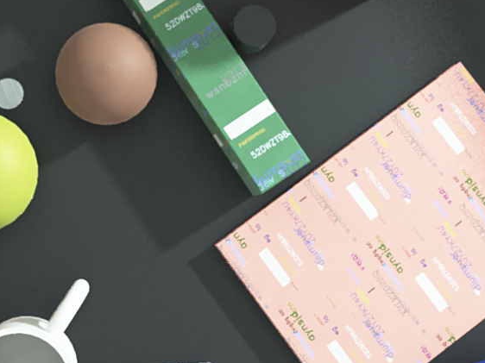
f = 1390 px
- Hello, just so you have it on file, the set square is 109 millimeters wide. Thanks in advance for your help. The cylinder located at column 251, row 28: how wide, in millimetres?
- 34 millimeters
